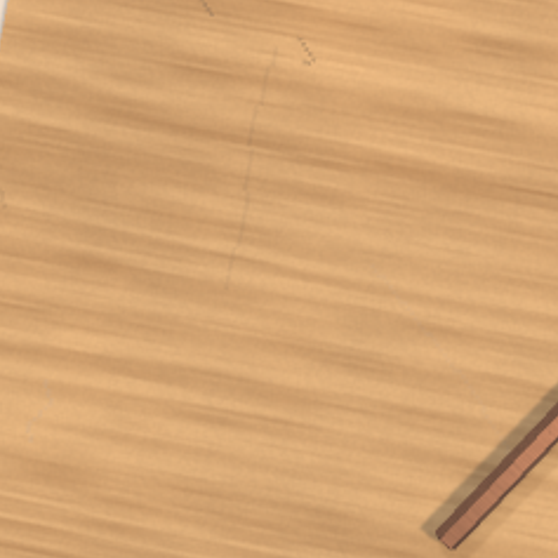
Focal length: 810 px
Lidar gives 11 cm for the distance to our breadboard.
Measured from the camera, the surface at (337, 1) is 13.4 cm away.
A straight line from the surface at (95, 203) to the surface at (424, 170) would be 5.4 cm long.
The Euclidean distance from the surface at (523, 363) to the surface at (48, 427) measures 7.9 cm.
